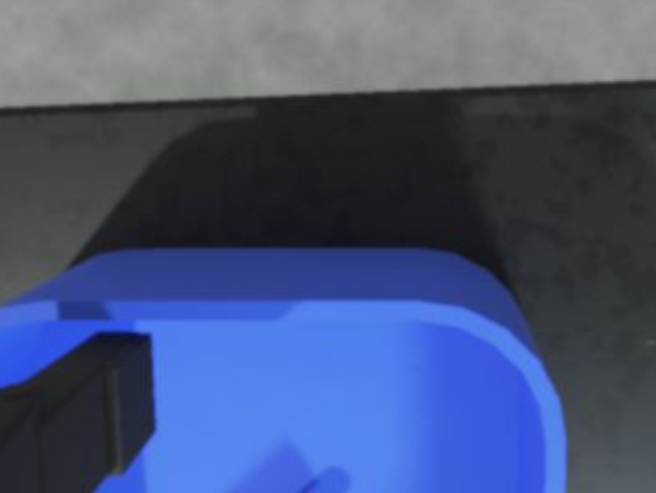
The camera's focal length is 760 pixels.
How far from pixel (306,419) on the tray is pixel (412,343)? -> ~0.032 meters
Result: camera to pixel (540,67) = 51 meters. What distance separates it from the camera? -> About 0.895 meters, going by the photo. Is 51 meters a typo?
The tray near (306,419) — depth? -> ~0.185 meters
